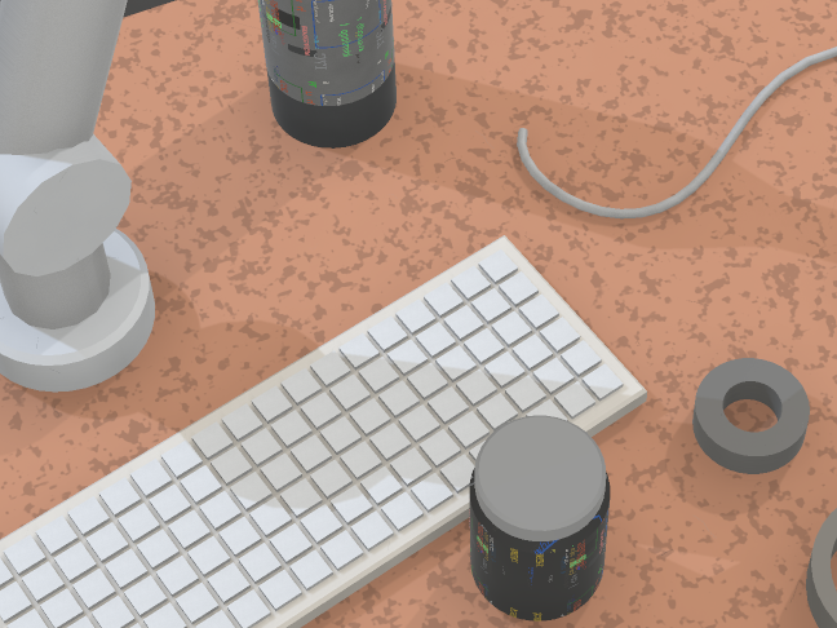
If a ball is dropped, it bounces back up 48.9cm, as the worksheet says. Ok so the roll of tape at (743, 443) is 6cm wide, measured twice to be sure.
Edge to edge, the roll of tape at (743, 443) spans 6cm.
